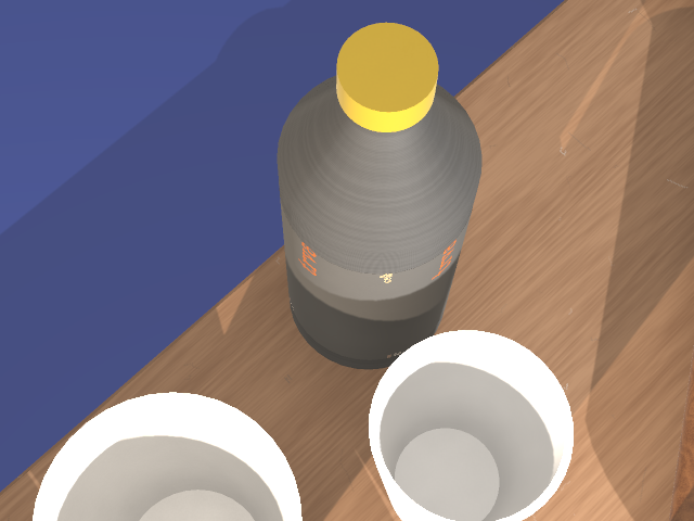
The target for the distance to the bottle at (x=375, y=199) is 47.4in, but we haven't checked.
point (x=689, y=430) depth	20.2in.
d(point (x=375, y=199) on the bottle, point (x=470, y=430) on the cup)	6.4in.
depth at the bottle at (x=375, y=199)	15.5in.
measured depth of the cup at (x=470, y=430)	20.6in.
